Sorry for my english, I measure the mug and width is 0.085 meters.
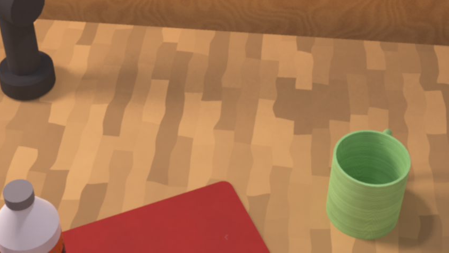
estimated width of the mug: 0.085 meters
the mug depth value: 0.913 meters
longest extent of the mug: 0.128 meters
